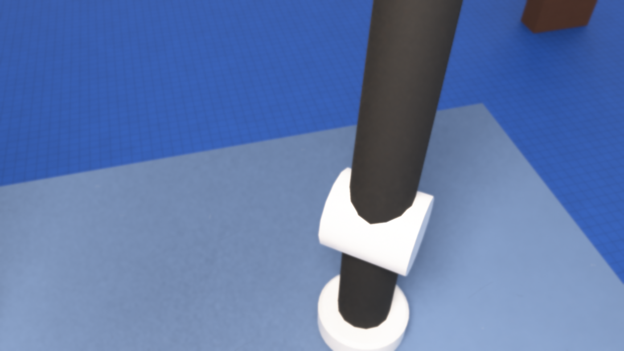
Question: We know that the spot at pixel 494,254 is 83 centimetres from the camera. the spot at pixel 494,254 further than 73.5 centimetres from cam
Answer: Yes.

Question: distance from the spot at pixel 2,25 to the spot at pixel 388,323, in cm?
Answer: I get 299.3 centimetres.

